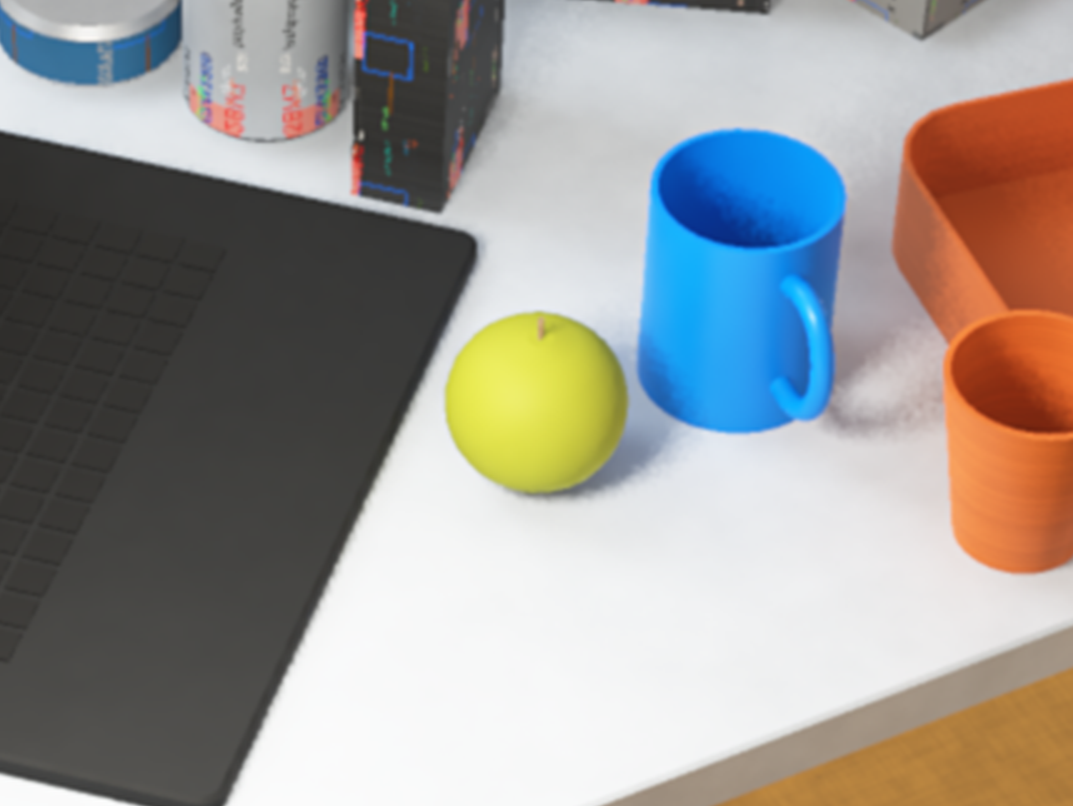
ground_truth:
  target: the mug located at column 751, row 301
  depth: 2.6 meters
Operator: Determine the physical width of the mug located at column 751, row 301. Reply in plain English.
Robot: 0.1 meters wide.
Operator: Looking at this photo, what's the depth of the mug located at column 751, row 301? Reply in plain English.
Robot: 2.6 meters from the camera.
